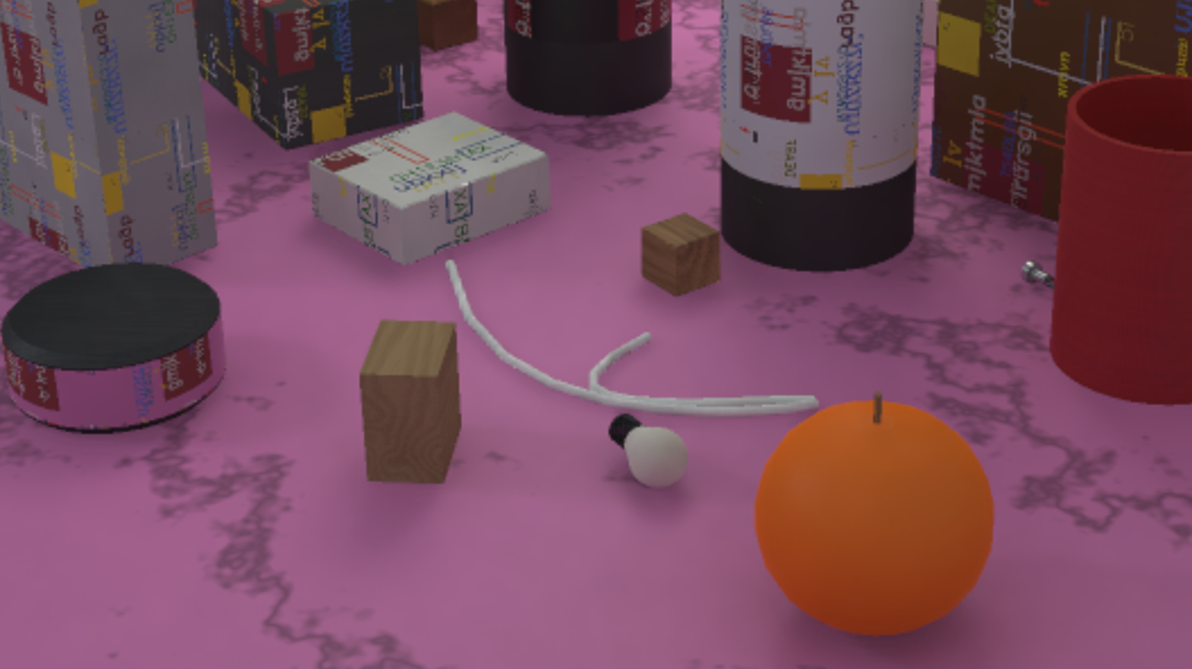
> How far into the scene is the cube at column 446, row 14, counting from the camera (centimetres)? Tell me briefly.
The cube at column 446, row 14 sits 118 cm from the camera.
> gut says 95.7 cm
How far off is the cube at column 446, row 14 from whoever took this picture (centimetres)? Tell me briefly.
The depth of the cube at column 446, row 14 is 118 cm.
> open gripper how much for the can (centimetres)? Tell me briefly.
The true width of the can is 8.2 cm.
